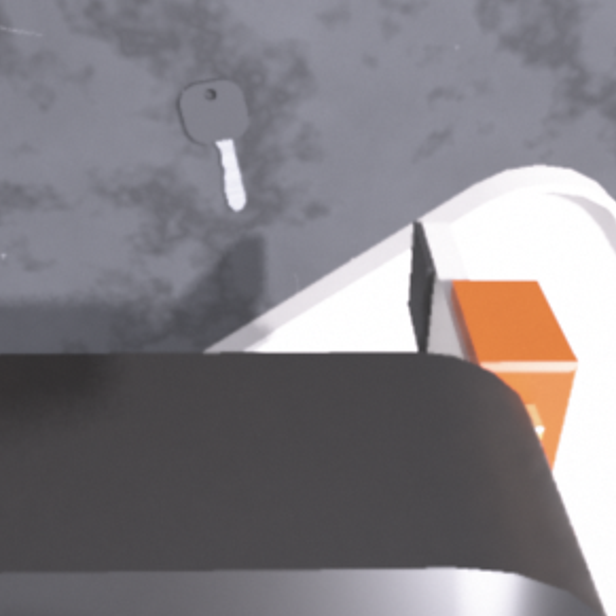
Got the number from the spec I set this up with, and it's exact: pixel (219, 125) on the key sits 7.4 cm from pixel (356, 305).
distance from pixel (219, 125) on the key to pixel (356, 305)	7.4 cm
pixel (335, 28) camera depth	17.5 cm
